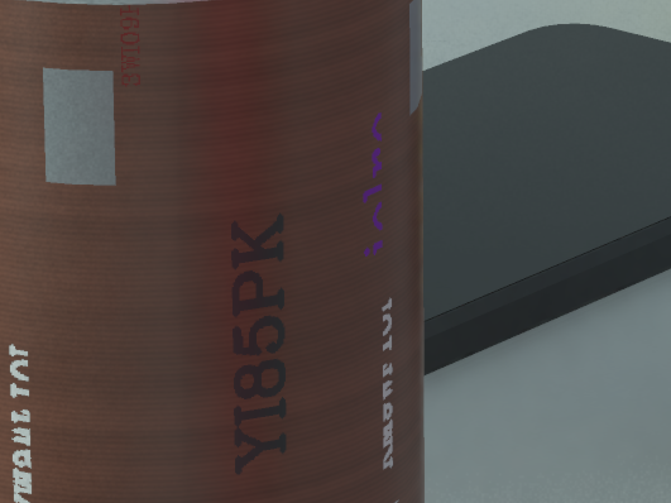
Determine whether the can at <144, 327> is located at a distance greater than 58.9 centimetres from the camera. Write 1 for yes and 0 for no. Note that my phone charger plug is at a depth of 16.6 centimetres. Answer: 1
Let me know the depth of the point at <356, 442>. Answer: Around 72.9 centimetres
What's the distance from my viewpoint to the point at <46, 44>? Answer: Around 70.2 centimetres
